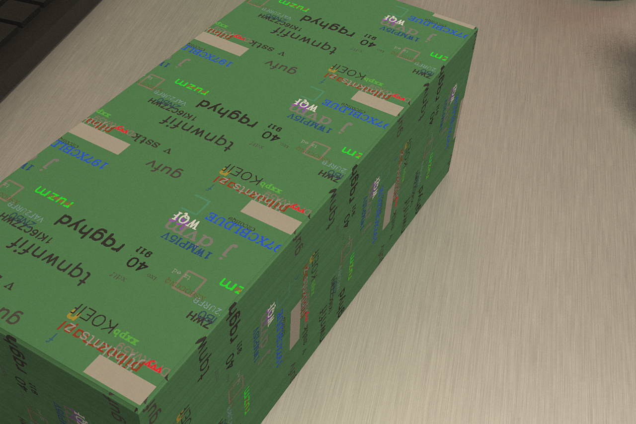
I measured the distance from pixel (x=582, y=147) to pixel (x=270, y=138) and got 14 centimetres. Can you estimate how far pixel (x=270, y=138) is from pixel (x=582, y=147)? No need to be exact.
14 centimetres.
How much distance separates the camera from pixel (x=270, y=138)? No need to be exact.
20 centimetres.
